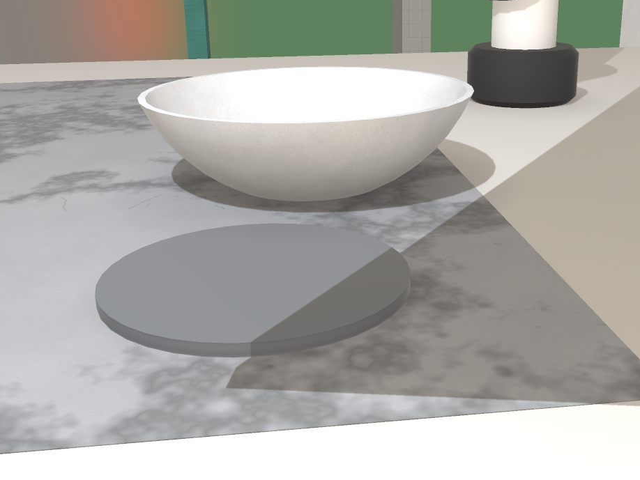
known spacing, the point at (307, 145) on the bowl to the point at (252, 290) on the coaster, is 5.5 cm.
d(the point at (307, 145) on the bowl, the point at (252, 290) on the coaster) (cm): 5.5
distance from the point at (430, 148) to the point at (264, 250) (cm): 7
